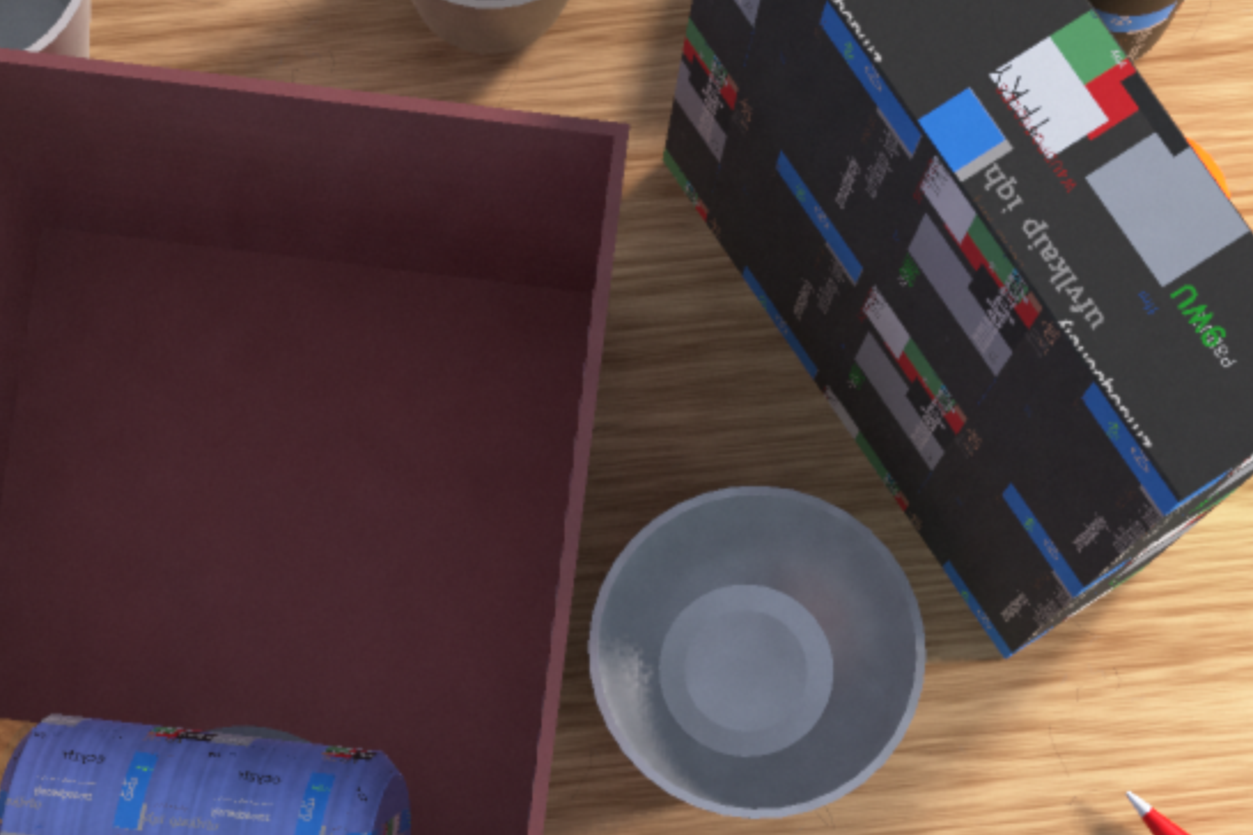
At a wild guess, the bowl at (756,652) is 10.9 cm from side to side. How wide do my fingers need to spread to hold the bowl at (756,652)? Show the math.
Depth ≈ 99.6 cm
Opposite edges: (590, 652), (923, 652)
Span in the image = 923 - 590 = 333 px
Focal length ≈ 3030 px
Actual span = depth * span in the image / focal length = 99.6 * 333 / 3030 = 10.9 cm
